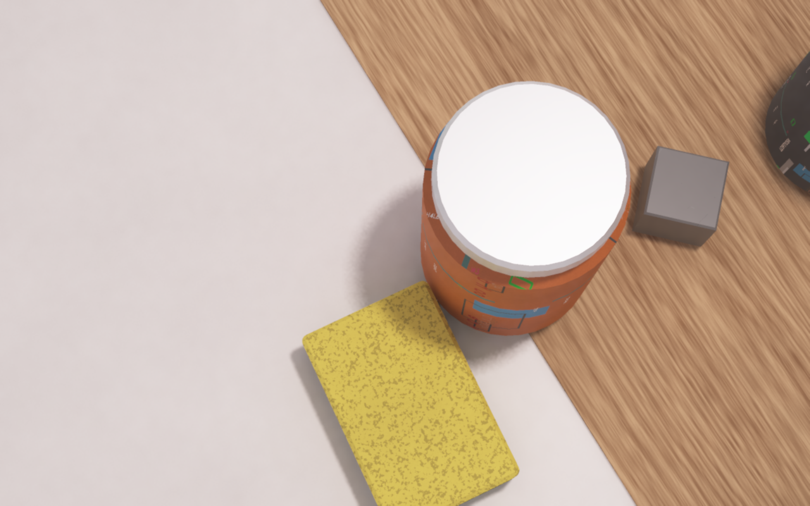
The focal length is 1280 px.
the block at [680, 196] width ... 38 millimetres
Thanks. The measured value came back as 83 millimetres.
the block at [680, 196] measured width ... 83 millimetres
